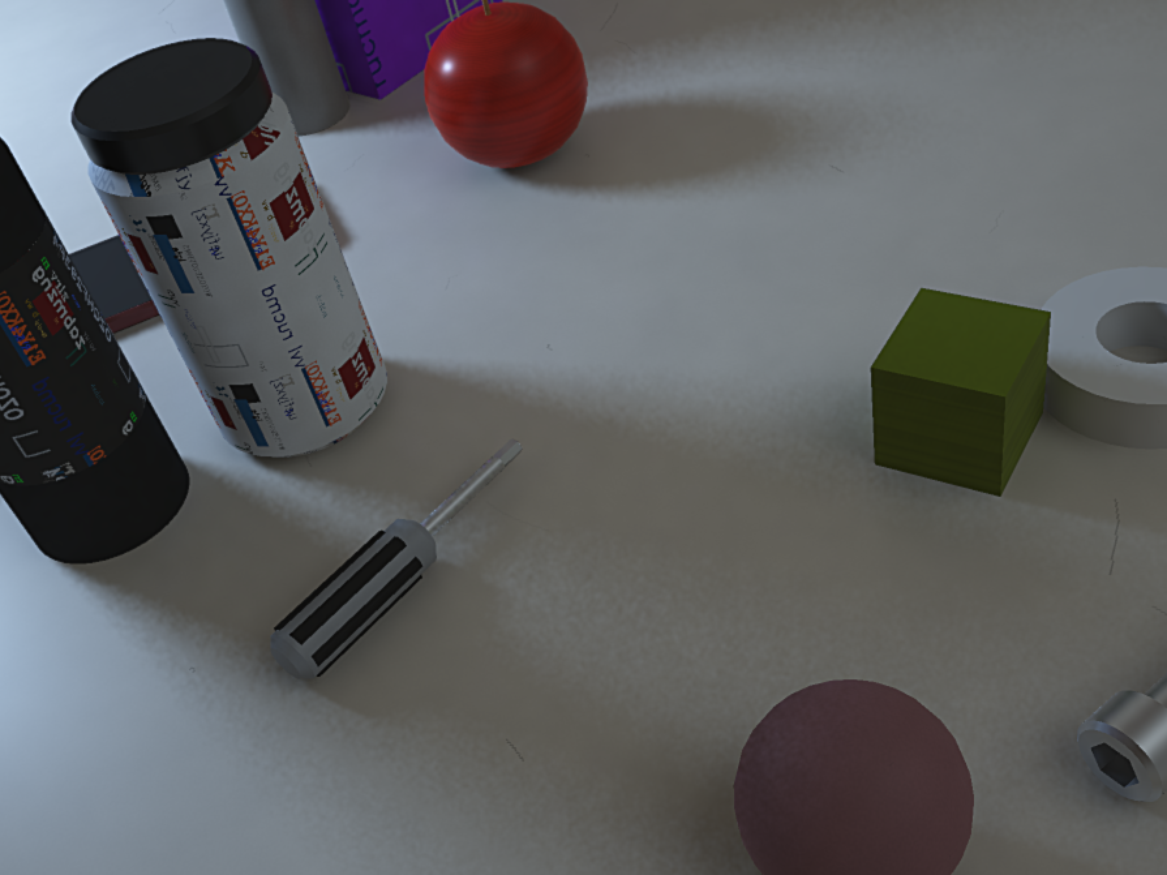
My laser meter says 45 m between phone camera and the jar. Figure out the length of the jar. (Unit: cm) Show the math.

45 m can't be right, so I'll go by the picture.
Distance from the camera ~ 45.4 cm
Opposite edges: (143, 52), (337, 440)
Span in the image = sqrt((337 - 143)**2 + (440 - 52)**2) = 434 px
Focal length ~ 1310 px
Real span = distance from the camera * span in the image / focal length = 45.4 * 434 / 1310 = 15.0 cm
